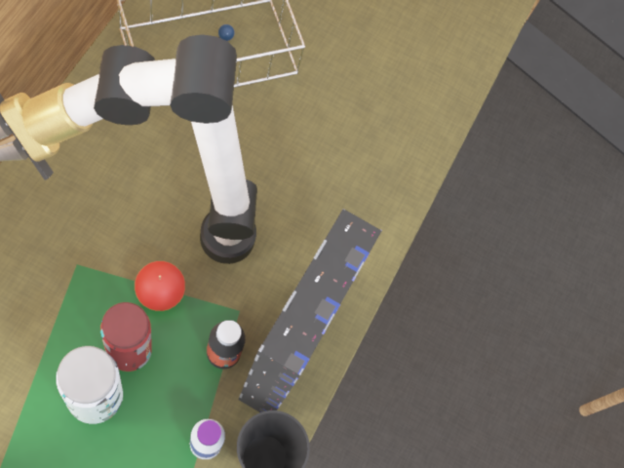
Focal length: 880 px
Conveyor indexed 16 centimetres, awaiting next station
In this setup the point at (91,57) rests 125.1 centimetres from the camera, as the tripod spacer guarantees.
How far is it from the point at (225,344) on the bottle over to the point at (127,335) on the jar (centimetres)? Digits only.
11.7
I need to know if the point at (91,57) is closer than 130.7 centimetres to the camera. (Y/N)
Y
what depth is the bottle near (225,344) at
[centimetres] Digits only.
103.6
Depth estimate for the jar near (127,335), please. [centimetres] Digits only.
99
